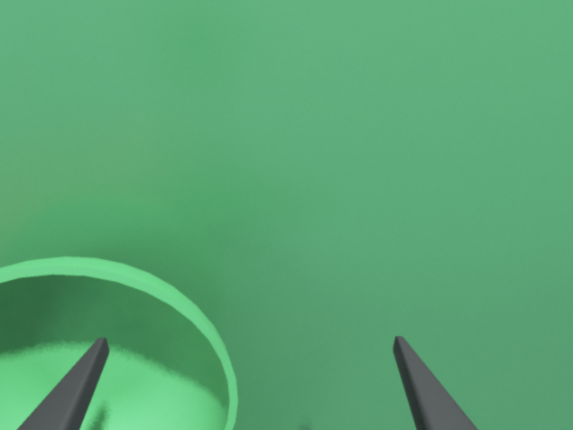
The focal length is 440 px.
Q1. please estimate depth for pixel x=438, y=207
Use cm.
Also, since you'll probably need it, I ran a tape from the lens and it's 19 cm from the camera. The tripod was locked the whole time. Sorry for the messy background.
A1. 19 cm

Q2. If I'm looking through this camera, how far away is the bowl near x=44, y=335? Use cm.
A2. ~17 cm

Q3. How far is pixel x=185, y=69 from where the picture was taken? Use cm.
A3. ~15 cm

